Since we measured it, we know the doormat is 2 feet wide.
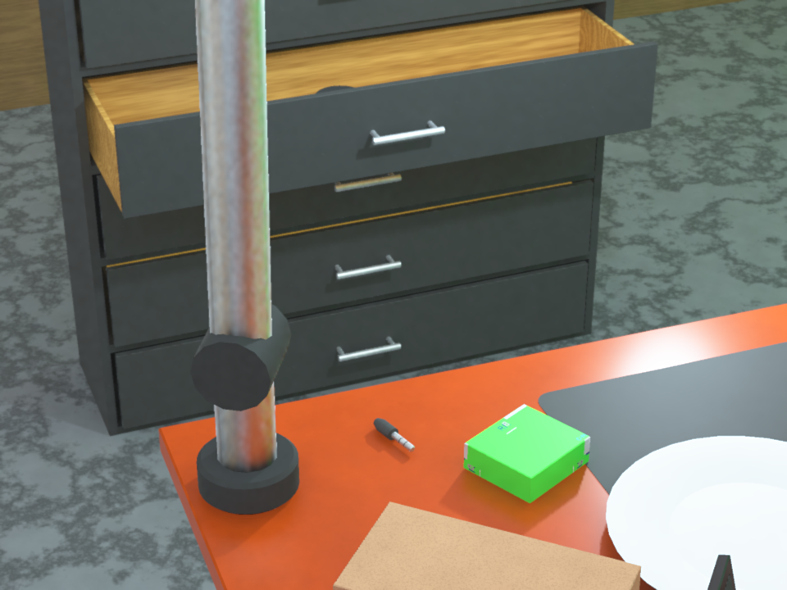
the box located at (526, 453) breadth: 0.3 feet.
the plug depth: 5.2 feet.
